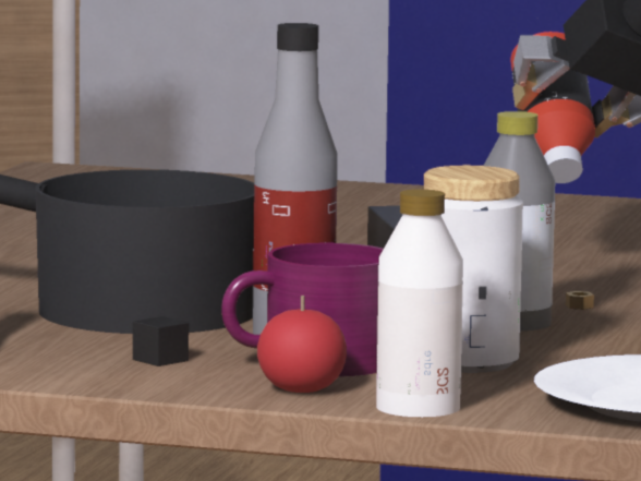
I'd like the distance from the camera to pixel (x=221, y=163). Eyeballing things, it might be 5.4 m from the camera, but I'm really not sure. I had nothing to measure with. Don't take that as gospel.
5.53 m
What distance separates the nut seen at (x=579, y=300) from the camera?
2.81 m
